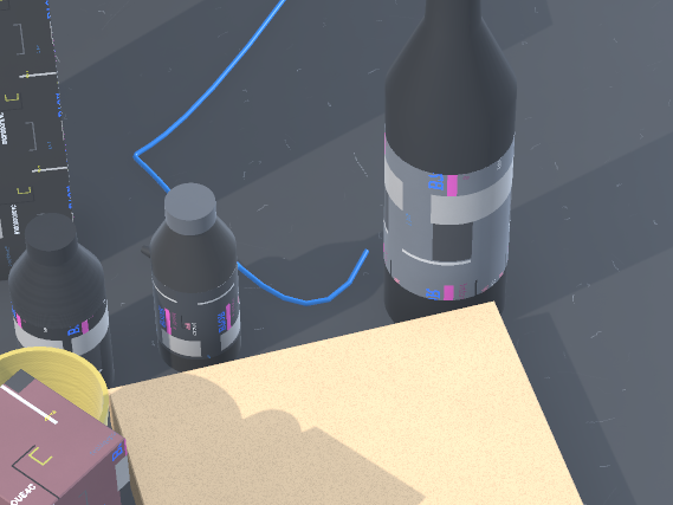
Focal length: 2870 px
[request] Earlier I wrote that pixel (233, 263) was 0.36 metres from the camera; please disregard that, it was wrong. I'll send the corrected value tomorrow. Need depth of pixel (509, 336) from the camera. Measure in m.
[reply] 1.73 metres
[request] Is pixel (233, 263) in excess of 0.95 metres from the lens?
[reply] Yes
